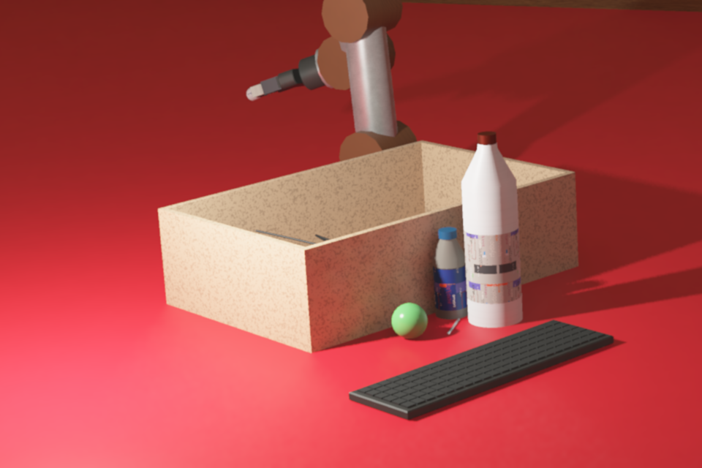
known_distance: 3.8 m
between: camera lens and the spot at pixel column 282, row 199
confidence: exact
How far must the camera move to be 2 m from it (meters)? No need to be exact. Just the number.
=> 1.8
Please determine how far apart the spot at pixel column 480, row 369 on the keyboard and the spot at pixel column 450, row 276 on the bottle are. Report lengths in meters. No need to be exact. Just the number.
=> 0.3
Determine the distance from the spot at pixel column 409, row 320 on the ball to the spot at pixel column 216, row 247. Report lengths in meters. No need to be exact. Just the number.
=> 0.4
